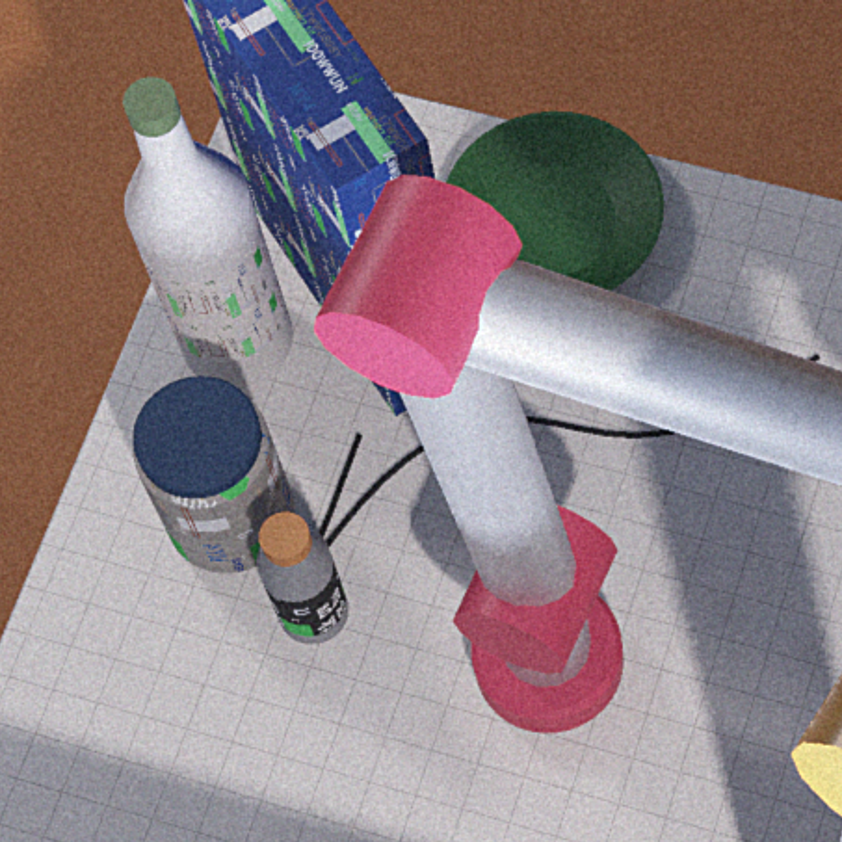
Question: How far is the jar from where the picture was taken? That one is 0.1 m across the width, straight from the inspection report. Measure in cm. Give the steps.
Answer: Physical span = 10.0 cm (given)
Edges: (153, 504), (273, 444)
Span in pixels = √((273 − 153)² + (504 − 444)²) = 134 px
Focal length ≈ 2670 px
Depth = focal length × physical span ÷ span in pixels = 2670 × 10.0 ÷ 134 = 199.3 cm
